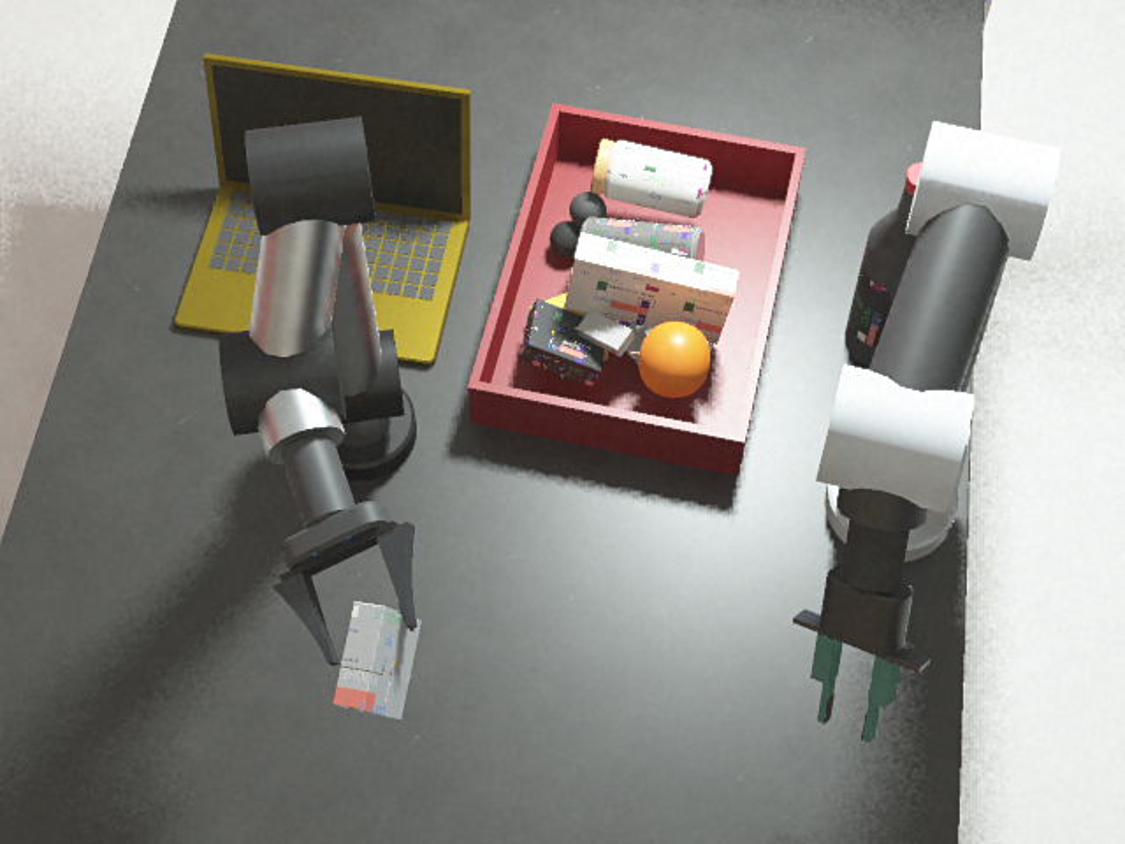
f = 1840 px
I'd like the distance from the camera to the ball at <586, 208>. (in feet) 6.8
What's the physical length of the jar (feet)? 0.4
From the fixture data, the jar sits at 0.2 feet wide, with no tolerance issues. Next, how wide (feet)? 0.2
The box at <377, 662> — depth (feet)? 4.7
